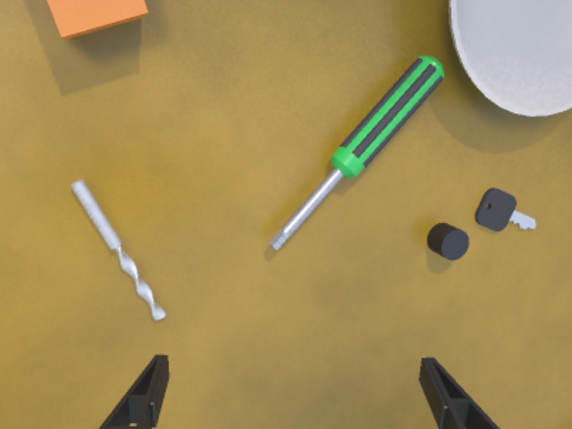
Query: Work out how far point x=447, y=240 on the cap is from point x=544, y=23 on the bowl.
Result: approx 13.2cm
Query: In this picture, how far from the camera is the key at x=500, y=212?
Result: It's 33.1cm away.
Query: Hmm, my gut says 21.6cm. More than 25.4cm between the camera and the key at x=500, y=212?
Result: yes
